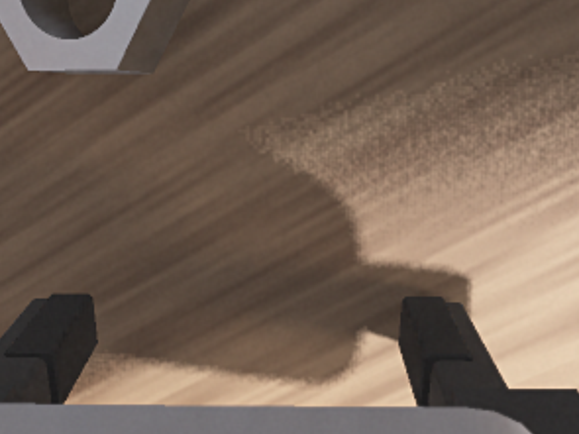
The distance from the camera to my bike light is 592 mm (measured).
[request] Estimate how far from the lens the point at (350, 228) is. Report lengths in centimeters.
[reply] 14.8
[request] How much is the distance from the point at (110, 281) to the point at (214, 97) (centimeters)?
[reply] 6
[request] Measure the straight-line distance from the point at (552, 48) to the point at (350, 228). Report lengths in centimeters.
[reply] 6.4
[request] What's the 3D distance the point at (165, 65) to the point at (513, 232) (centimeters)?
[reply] 9.7
